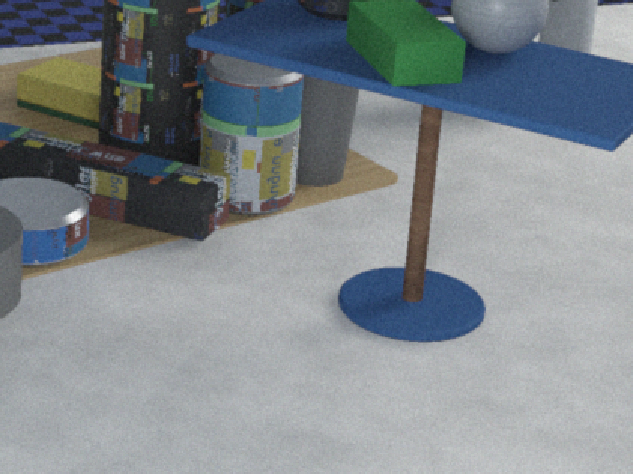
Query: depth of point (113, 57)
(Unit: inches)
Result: 53.1 inches.
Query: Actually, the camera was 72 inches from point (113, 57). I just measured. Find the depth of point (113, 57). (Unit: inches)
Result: 72 inches.
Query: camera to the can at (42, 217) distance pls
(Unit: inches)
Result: 66.2 inches.
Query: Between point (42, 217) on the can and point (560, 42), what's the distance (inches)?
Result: 29.5 inches.
